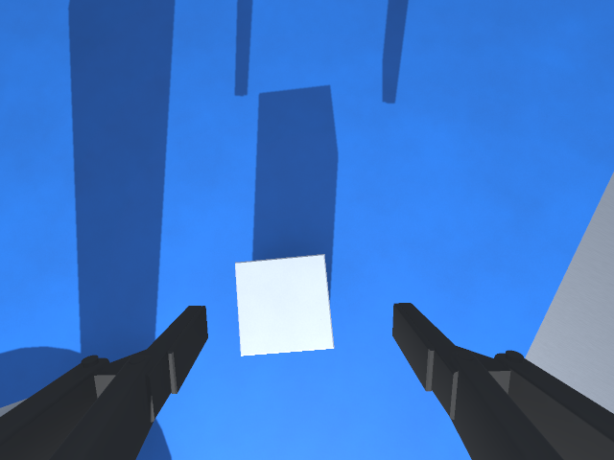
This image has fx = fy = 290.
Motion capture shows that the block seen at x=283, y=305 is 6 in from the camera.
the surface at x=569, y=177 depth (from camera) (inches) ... 8.2
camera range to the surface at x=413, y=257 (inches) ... 8
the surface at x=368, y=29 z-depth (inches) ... 8.9
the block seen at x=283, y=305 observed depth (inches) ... 6
